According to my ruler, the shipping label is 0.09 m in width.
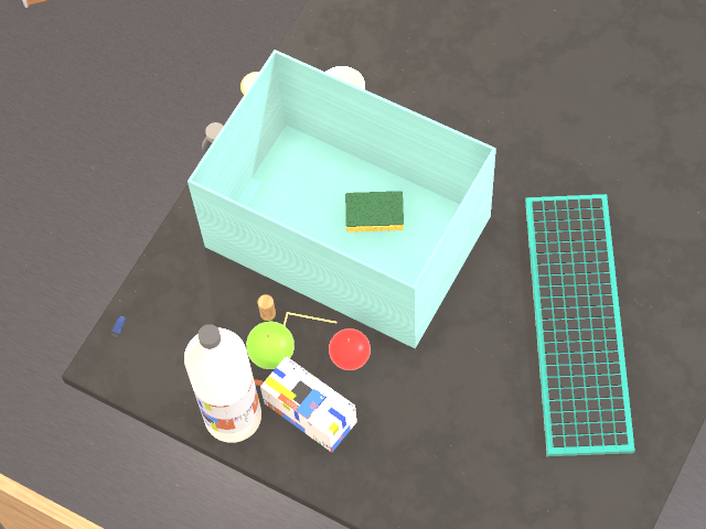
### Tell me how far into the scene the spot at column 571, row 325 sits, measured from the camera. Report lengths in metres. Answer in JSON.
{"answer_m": 2.52}

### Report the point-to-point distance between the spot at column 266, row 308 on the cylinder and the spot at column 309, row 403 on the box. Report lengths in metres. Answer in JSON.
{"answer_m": 0.18}

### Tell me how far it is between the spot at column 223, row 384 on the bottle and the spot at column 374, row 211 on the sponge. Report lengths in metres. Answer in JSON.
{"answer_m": 0.47}

